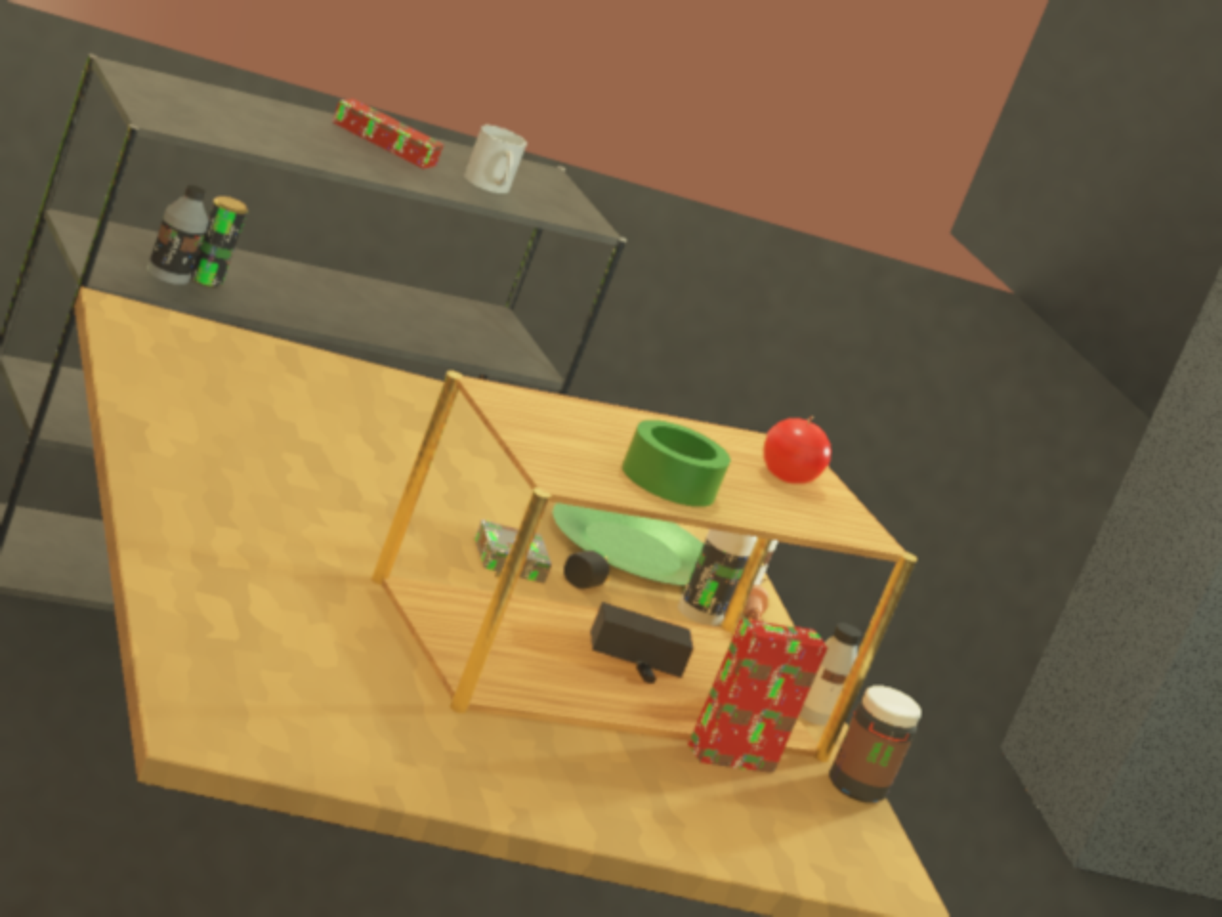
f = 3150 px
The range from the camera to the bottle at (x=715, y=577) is 3.72 m.
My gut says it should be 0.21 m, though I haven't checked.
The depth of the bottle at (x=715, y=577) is 3.72 m.
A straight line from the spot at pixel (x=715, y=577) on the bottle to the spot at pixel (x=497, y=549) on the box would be 0.26 m long.
